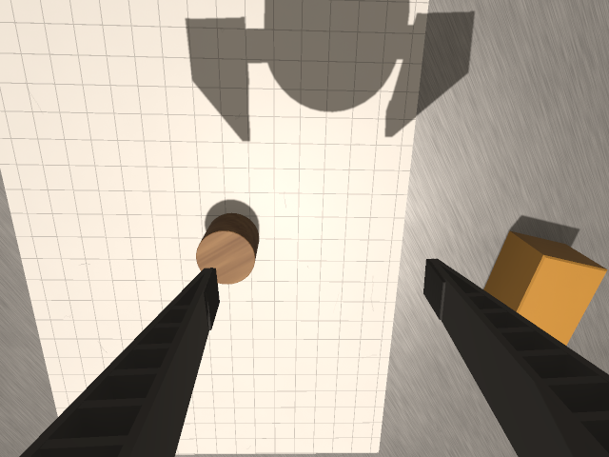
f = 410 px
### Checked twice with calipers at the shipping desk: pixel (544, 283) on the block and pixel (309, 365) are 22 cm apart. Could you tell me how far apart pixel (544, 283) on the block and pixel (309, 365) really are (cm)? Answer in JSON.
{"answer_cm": 22}

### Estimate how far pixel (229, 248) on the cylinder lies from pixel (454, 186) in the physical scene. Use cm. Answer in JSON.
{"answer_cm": 19.3}

